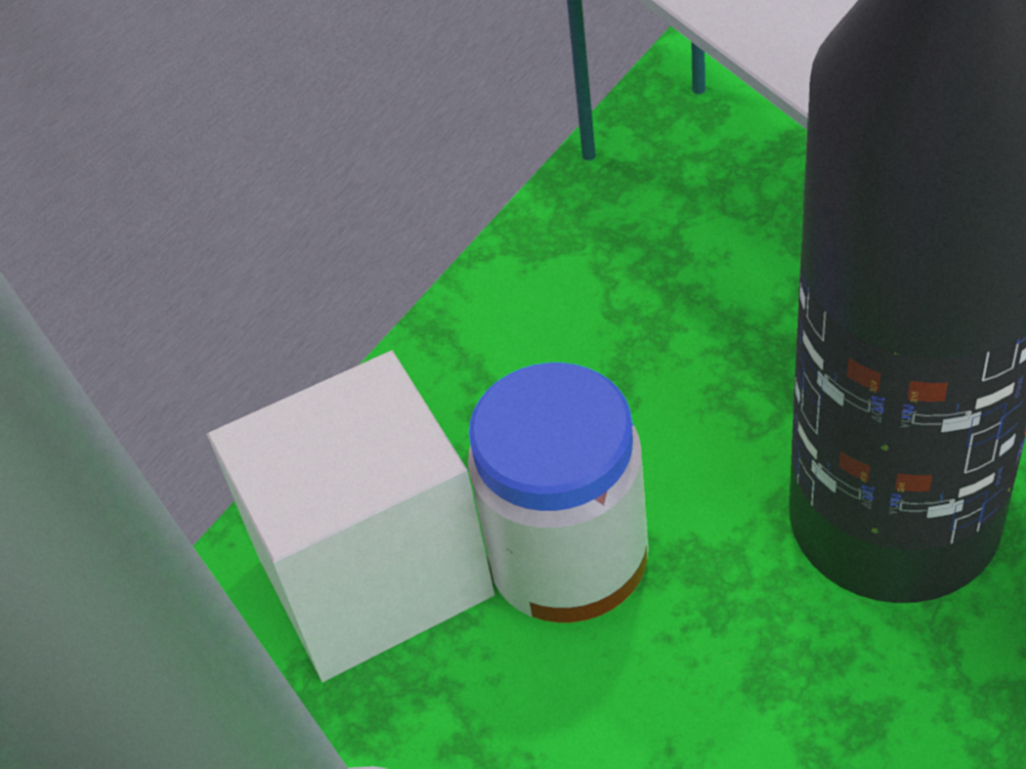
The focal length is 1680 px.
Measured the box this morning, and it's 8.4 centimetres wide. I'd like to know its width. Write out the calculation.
Real size = 8.4 cm (from the question)
Answer: 8.4 cm
